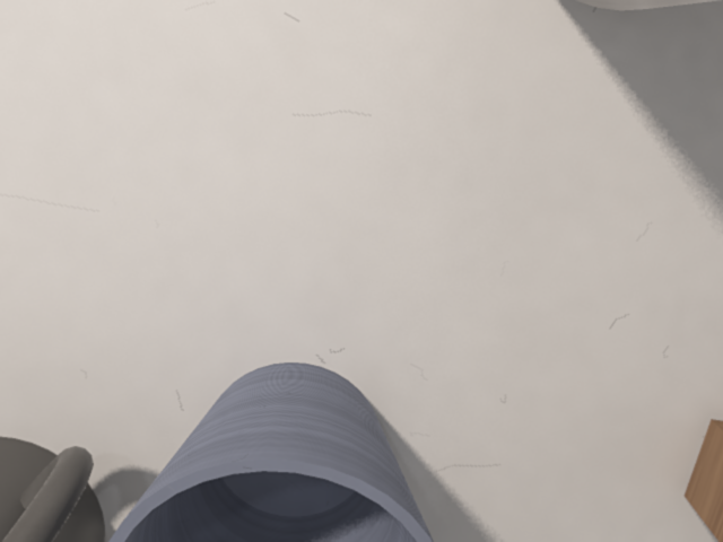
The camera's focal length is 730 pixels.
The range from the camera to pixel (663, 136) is 0.22 meters.
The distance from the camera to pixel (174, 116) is 0.21 meters.
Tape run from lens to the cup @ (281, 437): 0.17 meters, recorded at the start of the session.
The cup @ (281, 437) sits 0.17 meters from the camera.
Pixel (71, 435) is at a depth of 0.24 meters.
